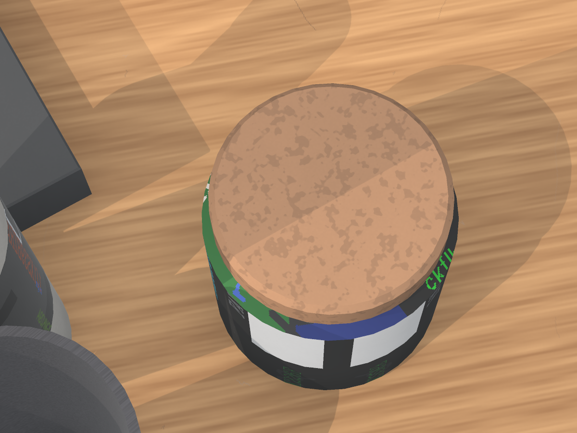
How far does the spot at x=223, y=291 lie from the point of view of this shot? 17.2 inches
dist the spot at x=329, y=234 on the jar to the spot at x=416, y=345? 3.7 inches
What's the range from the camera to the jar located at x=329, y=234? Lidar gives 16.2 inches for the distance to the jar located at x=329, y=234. 16.2 inches
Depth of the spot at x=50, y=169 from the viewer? 19.4 inches
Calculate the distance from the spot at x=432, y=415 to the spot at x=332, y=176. 4.5 inches
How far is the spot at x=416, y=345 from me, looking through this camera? 19.3 inches
